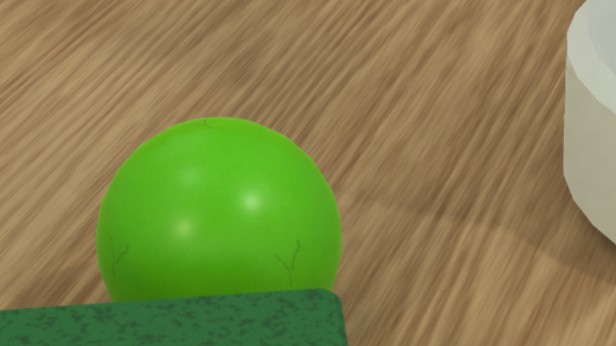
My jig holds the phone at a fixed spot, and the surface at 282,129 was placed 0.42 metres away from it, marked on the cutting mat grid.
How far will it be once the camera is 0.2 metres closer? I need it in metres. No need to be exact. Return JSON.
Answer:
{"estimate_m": 0.22}
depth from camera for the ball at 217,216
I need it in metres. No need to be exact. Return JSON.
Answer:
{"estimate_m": 0.31}
